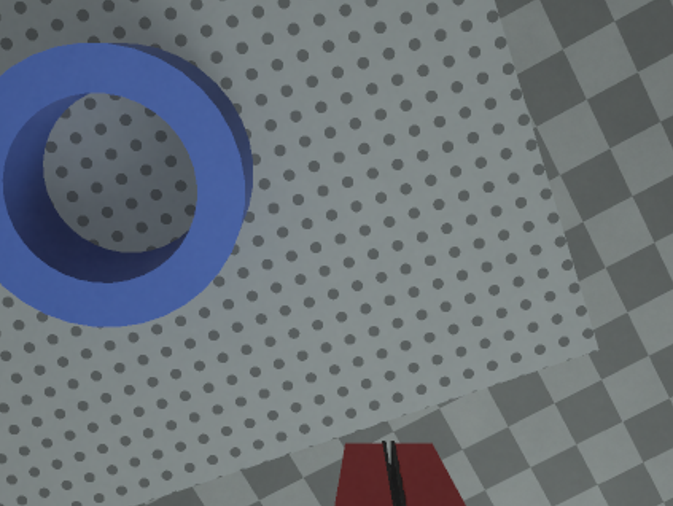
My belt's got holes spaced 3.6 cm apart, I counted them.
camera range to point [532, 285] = 37.6 cm
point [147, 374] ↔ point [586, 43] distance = 25.4 cm
